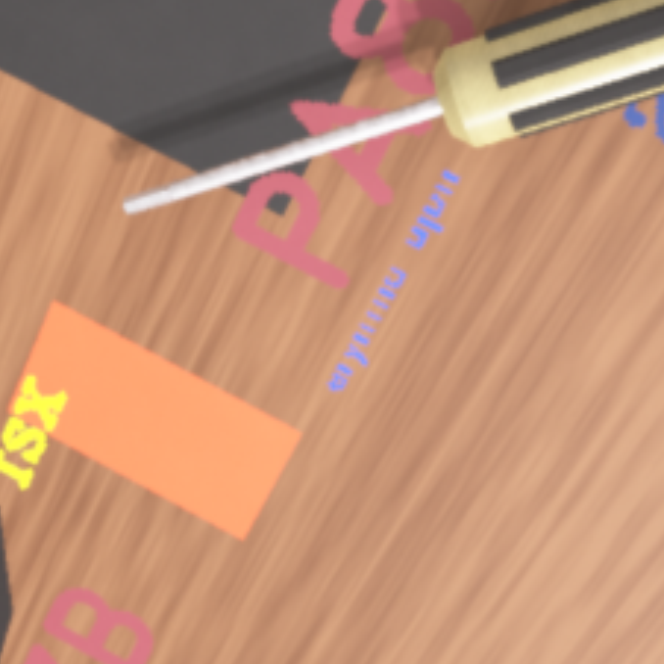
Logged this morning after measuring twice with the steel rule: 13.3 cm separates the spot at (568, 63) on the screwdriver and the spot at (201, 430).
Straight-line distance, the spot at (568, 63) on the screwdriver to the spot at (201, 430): 13.3 cm.
